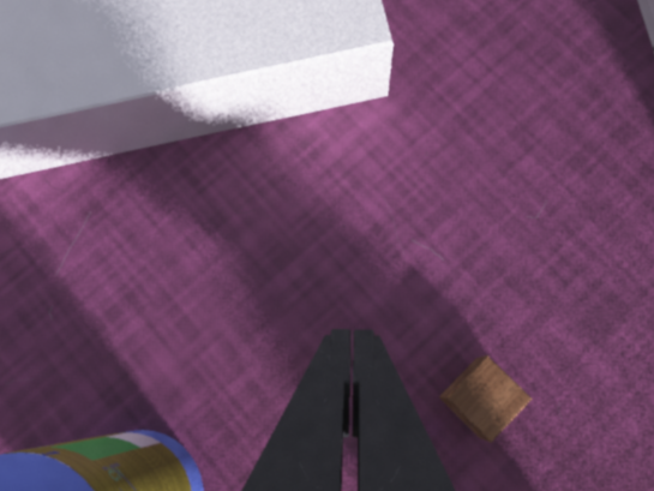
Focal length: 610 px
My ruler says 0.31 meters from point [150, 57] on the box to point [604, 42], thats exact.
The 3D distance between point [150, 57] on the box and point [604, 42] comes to 0.31 meters.
